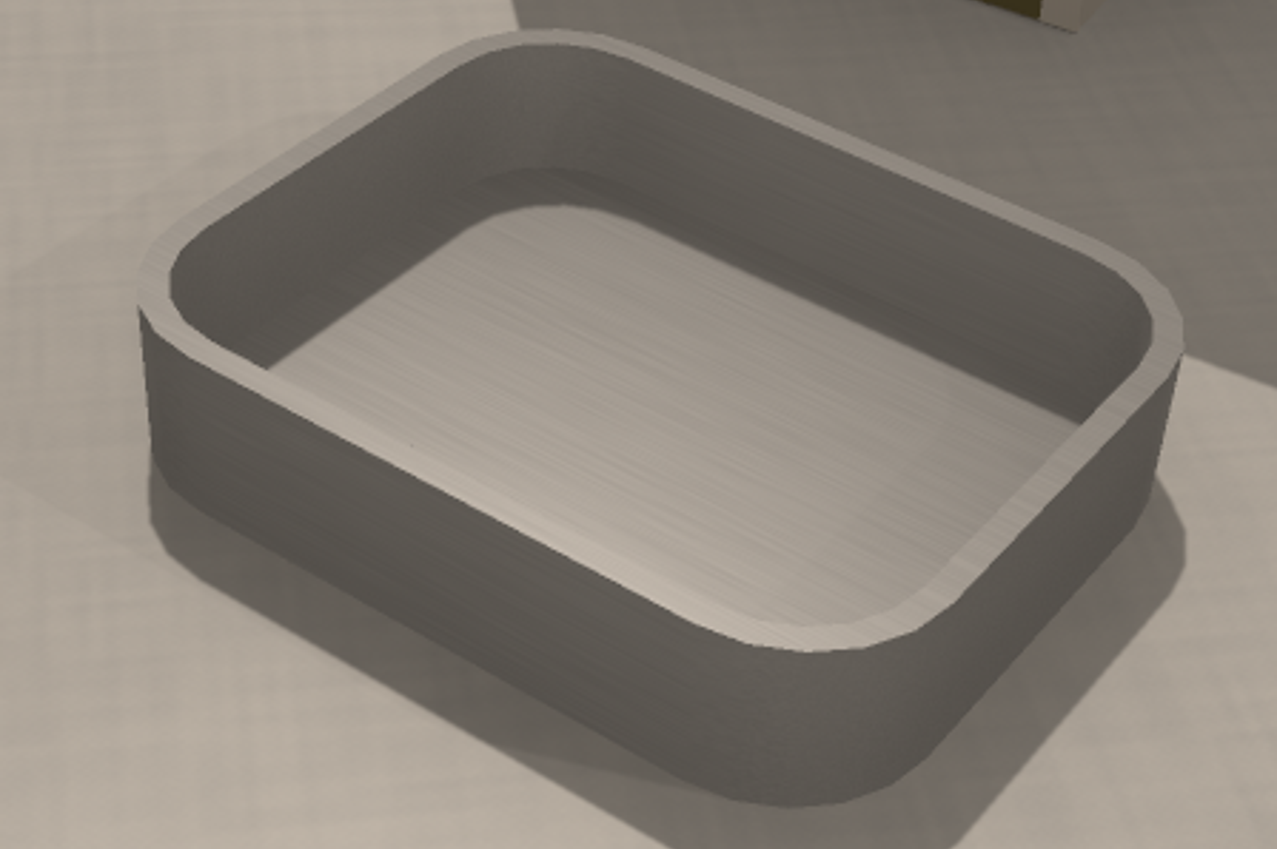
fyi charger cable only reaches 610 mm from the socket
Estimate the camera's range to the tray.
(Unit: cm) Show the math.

Real size ~ 9.6 cm
Edges: (265, 163), (1062, 606)
Apparent size = sqrt((1062 - 265)**2 + (606 - 163)**2) = 912 px
Focal length ~ 2640 px
Depth = focal length * real size / apparent size = 2640 * 9.6 / 912 = 27.8 cm
